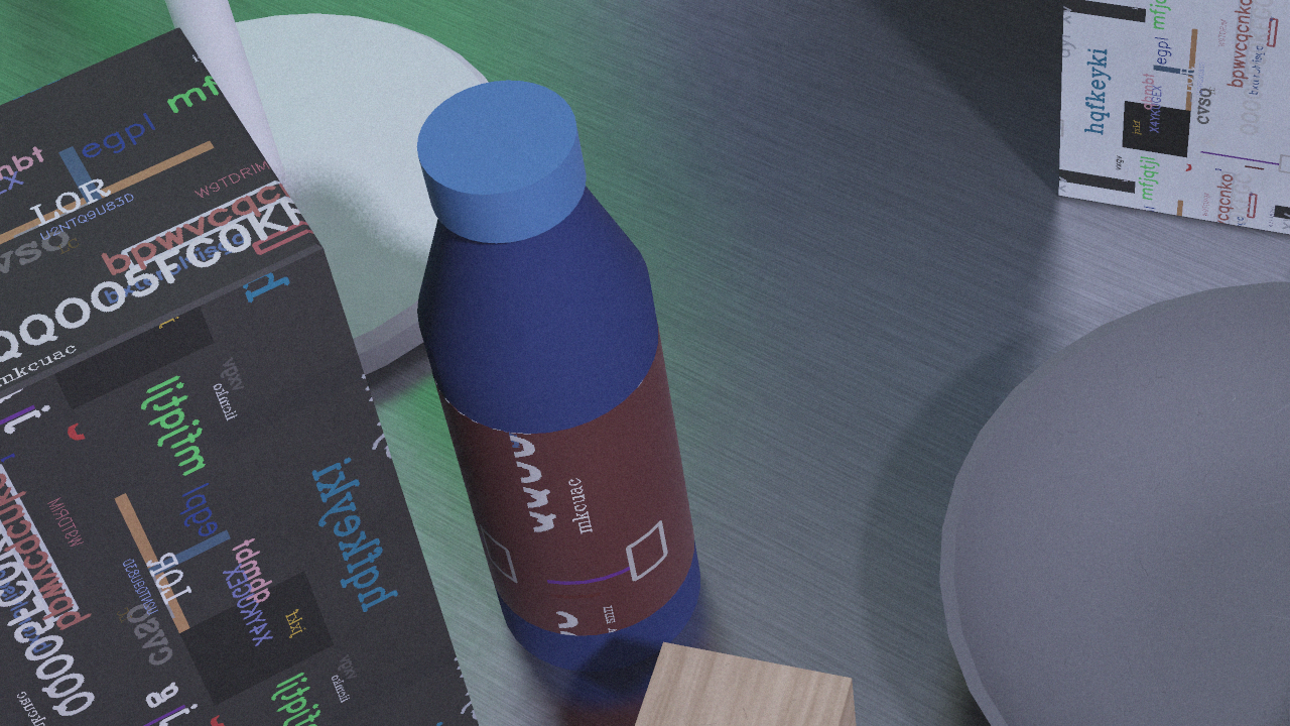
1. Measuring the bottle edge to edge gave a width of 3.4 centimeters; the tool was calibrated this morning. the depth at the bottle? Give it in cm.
33.7 centimeters
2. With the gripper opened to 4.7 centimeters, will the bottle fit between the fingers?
yes
